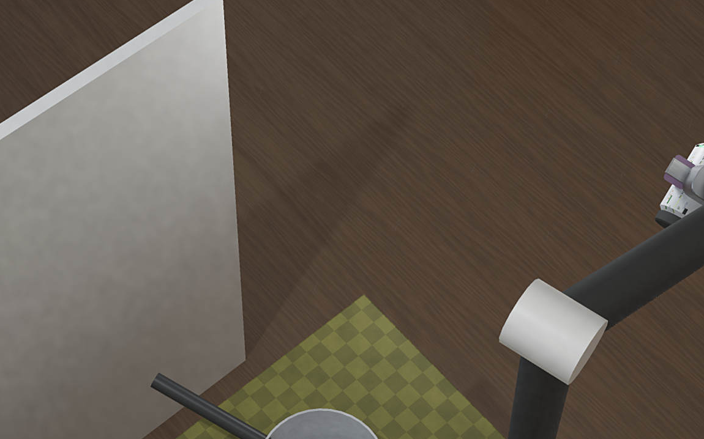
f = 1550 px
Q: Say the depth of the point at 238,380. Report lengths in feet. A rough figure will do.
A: Maybe 10 feet.
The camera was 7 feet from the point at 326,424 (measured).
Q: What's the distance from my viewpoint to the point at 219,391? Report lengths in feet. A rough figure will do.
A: 10 feet.
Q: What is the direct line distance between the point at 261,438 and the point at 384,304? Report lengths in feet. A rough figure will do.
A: 4 feet
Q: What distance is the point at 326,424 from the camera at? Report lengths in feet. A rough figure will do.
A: Depth: 7 feet.
